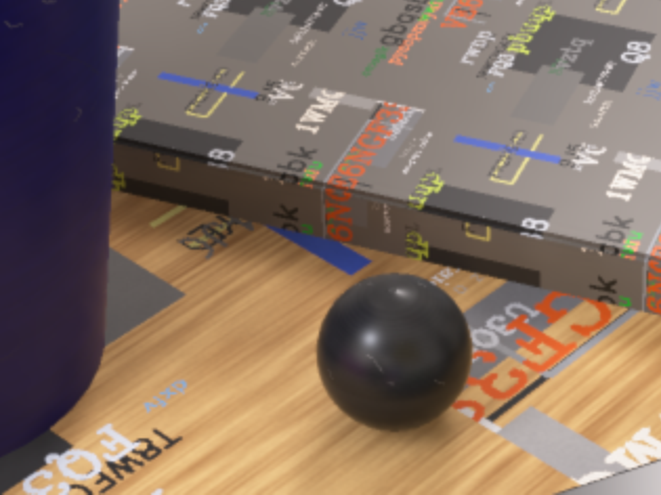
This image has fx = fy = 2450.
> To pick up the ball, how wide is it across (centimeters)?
2.5 cm
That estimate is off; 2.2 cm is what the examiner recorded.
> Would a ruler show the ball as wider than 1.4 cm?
yep
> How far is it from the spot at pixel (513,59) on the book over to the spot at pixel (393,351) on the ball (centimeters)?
8.9 cm
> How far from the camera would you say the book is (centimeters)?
42.5 cm
